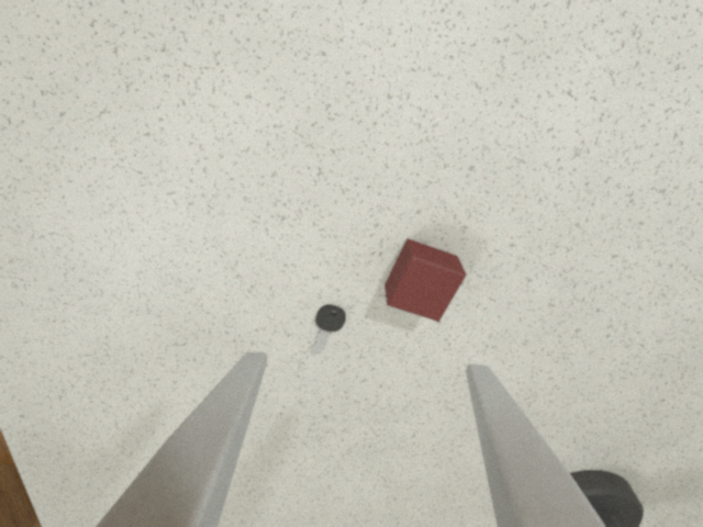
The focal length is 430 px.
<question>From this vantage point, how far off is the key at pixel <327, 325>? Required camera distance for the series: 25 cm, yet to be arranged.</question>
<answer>28.8 cm.</answer>
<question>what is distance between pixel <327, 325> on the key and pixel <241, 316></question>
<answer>5.8 cm.</answer>
